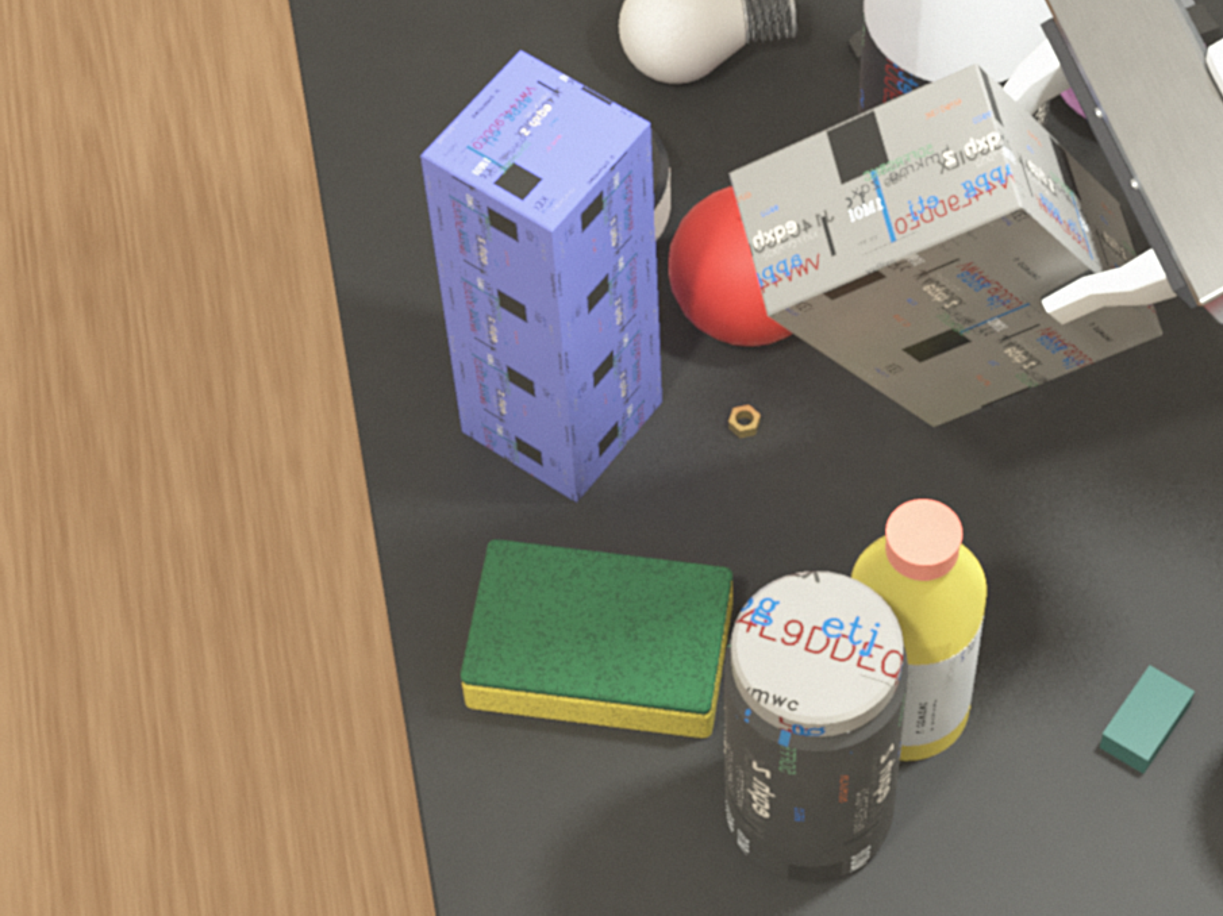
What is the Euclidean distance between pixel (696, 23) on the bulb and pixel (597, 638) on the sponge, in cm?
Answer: approximately 33 cm
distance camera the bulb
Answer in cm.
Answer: approximately 145 cm
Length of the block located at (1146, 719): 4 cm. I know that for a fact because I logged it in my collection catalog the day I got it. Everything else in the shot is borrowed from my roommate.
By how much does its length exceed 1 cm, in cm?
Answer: 3 cm
